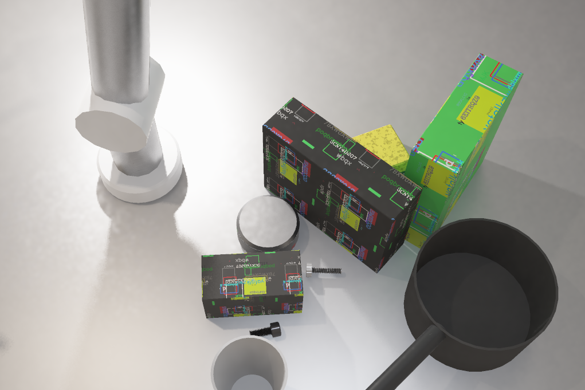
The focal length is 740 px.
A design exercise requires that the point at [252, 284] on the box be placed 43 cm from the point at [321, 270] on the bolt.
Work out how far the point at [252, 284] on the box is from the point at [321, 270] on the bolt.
approx. 11.3 cm
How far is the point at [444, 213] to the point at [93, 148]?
approx. 51.3 cm
